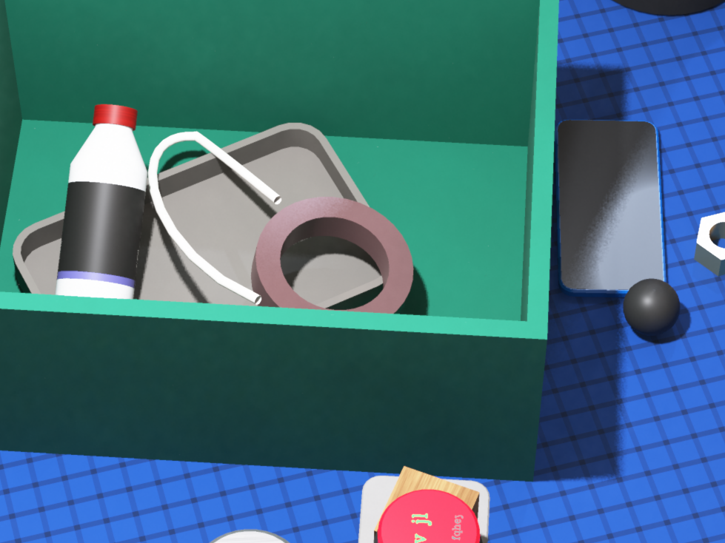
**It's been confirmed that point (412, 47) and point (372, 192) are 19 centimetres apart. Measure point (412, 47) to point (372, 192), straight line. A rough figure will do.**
As the crow flies, point (412, 47) to point (372, 192) is 19 centimetres.

